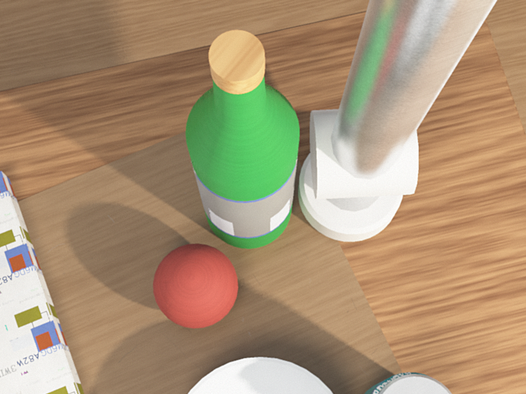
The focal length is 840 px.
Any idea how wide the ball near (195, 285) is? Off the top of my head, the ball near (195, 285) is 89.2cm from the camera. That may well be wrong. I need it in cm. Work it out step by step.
Depth ≈ 67.1 cm
Endpoints: (153, 285), (237, 285)
Span in the image = 237 - 153 = 84 px
Physical span = depth · span in the image / focal length = 67.1 · 84 / 840 = 6.7 cm
